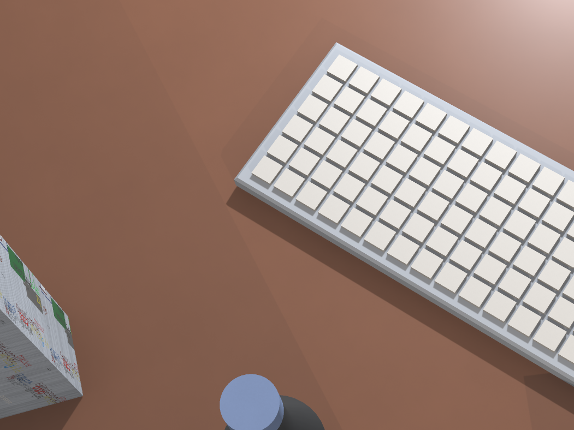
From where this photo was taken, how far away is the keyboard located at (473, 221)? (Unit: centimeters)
roughly 93.5 centimetres

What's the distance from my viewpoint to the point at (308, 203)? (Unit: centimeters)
roughly 95.1 centimetres

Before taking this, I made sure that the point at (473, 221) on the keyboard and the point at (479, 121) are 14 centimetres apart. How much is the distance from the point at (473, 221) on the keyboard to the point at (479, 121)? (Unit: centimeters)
14 centimetres

